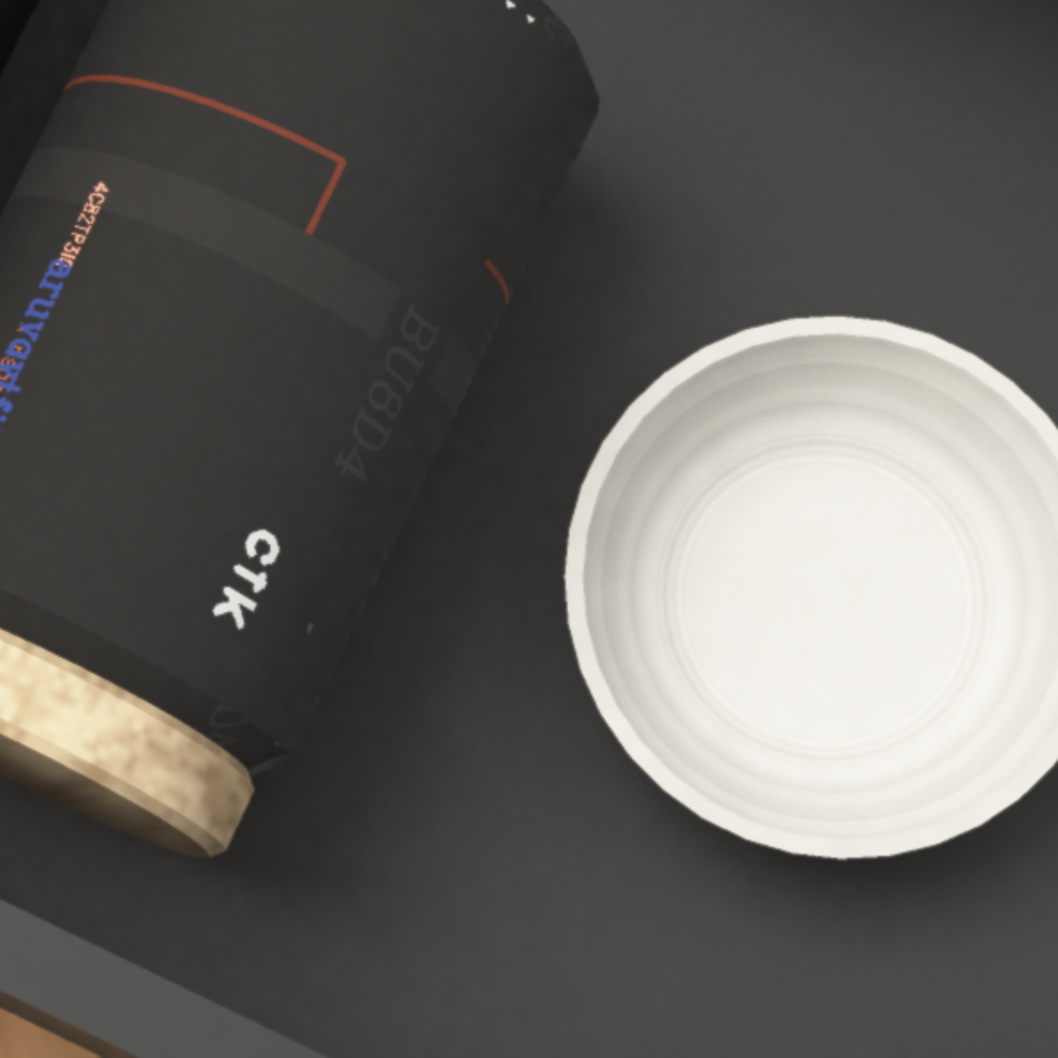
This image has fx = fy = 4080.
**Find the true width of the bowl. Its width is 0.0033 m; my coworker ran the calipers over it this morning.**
About 0.093 m, going by the photo. Is 0.0033 m a typo?

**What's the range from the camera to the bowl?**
Around 0.715 m.

